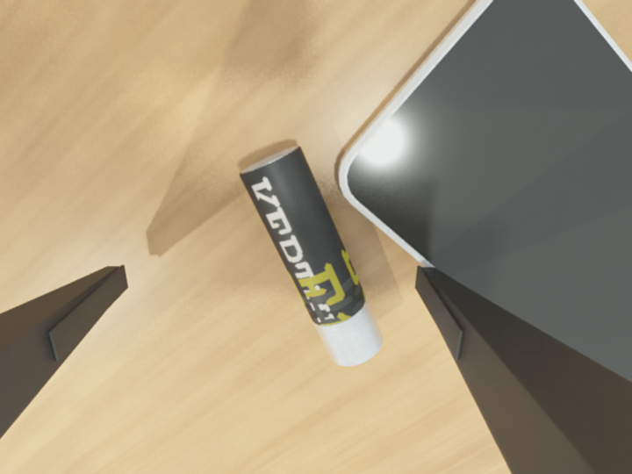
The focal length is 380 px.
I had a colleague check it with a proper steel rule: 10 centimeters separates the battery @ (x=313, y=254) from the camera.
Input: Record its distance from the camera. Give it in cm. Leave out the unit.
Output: 10
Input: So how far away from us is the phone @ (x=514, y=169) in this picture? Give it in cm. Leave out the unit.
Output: 10
